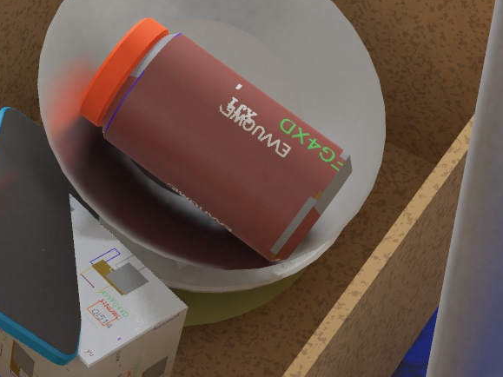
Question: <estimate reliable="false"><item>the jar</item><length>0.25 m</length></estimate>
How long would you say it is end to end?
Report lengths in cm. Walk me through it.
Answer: Depth ≈ 68.0 cm
Edges: (106, 58), (320, 215)
Span in the image = √((320 - 106)² + (215 - 58)²) = 265 px
Focal length ≈ 1350 px
Real span = depth × span in the image / focal length = 68.0 × 265 / 1350 = 13.3 cm
